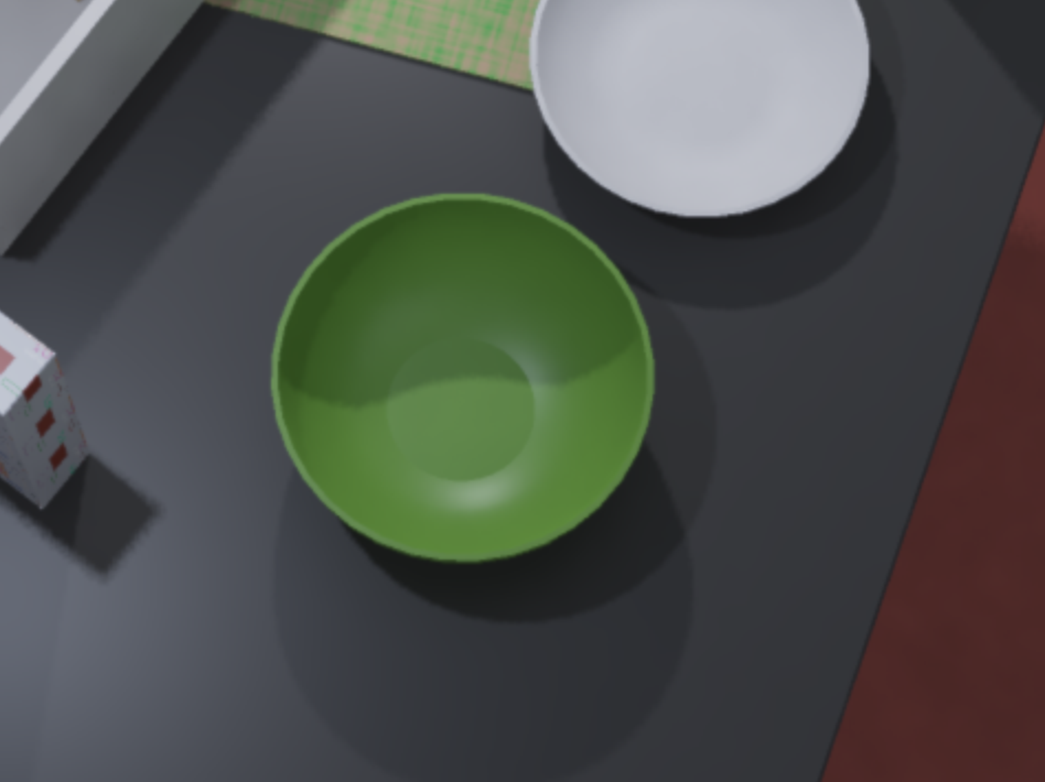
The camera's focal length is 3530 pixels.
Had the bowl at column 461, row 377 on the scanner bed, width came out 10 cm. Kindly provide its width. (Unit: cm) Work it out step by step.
Actual size = 10.0 cm (your figure)
No estimate is needed, so the answer is 10.0 cm.
